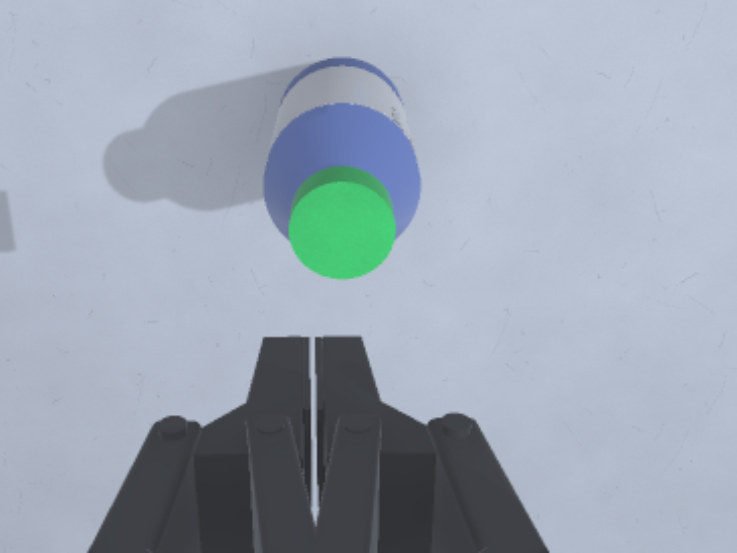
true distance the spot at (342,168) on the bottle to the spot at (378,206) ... 16 mm
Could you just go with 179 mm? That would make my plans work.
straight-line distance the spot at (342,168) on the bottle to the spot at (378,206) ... 16 mm
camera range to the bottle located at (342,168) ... 248 mm
